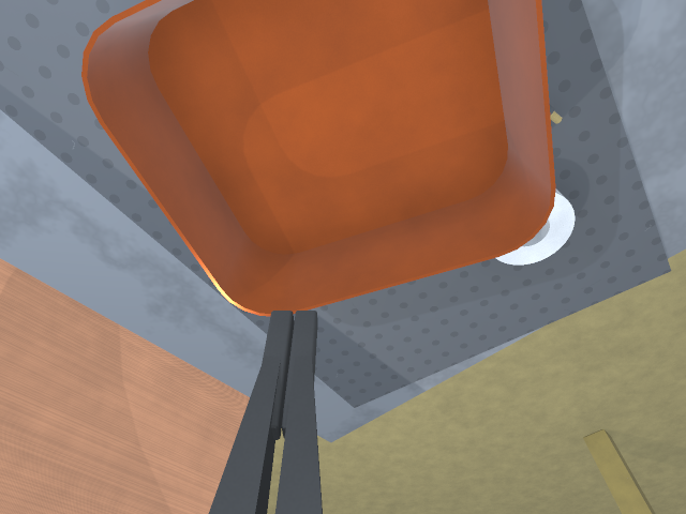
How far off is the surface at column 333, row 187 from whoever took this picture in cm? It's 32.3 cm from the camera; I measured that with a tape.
32.3 cm

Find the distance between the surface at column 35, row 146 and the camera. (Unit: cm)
Around 30.9 cm

